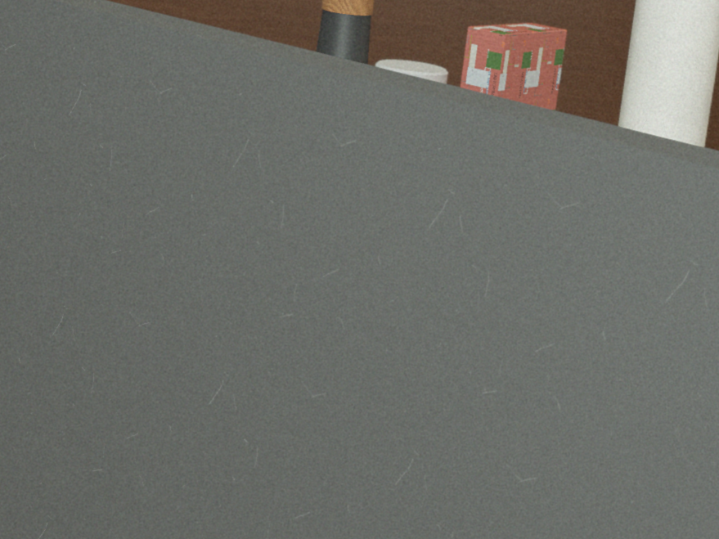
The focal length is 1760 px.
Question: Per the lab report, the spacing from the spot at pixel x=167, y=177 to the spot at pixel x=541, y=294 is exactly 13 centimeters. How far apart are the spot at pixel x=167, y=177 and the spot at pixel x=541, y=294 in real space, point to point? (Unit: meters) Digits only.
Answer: 0.13

